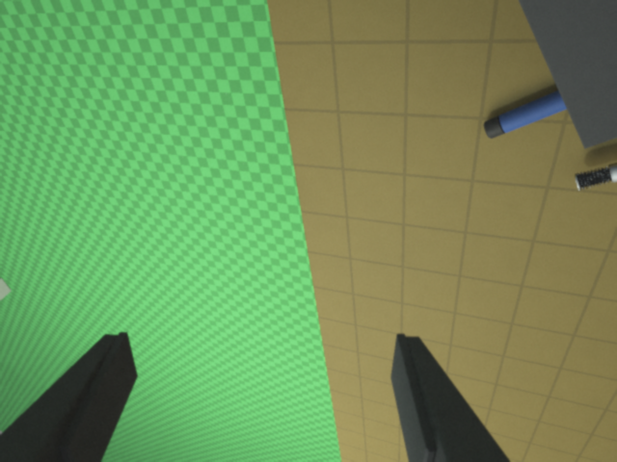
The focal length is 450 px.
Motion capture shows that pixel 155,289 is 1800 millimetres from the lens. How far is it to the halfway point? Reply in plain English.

Going by the figure you gave, it's 900 millimetres.

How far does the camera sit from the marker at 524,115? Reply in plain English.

Depth: 275 millimetres.

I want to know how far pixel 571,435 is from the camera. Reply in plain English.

479 millimetres.

